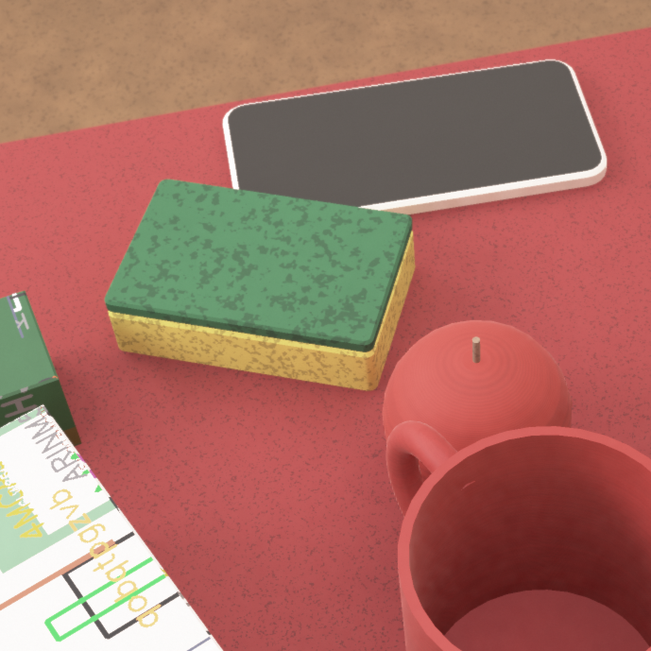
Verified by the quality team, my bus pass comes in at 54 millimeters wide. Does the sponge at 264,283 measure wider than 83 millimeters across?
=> nope
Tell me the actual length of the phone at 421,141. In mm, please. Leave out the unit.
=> 147
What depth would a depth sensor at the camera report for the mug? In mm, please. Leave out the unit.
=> 505
